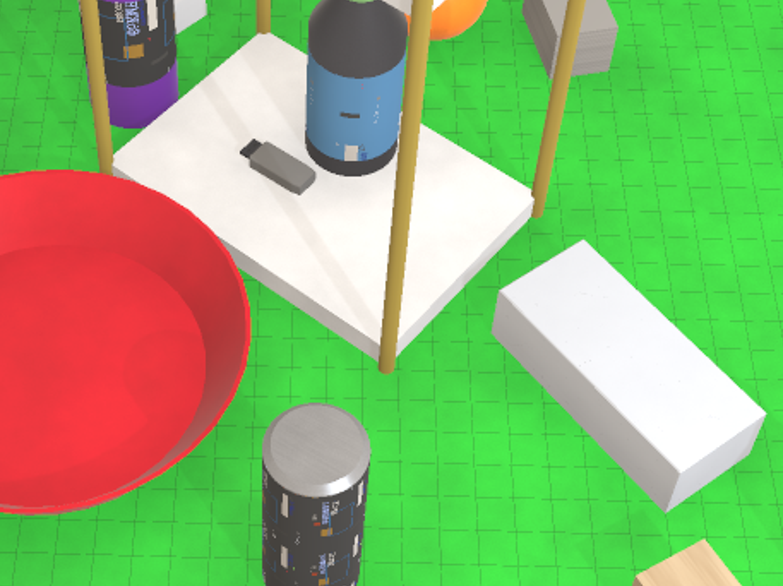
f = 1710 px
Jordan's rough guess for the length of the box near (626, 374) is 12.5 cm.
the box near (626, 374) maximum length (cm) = 15.8
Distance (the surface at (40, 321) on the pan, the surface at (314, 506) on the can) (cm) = 27.6
